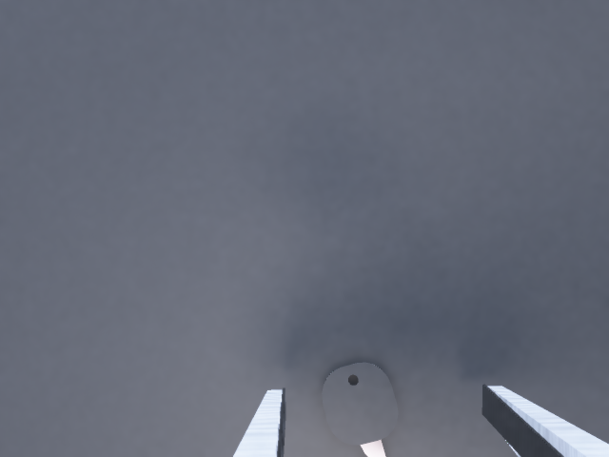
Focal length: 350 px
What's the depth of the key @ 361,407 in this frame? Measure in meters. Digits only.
0.134
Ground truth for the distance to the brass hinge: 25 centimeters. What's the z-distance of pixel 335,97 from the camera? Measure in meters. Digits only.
0.179
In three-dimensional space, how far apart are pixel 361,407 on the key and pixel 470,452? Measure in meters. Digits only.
0.042
